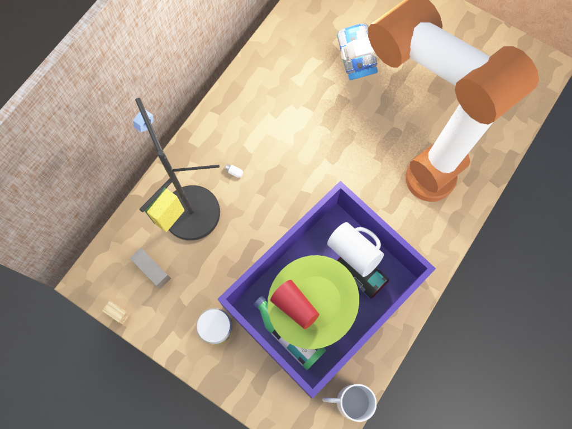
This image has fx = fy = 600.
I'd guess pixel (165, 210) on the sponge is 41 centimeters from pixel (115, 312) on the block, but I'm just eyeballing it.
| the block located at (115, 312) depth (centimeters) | 141.4 |
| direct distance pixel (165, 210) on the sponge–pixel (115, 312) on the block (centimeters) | 33 |
